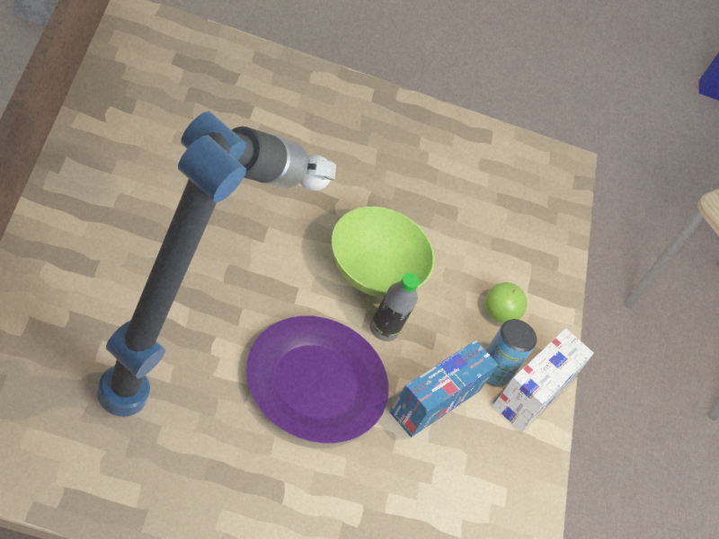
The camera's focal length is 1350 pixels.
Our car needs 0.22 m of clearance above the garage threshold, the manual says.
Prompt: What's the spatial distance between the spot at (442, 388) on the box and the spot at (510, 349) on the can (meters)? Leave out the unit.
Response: 0.14

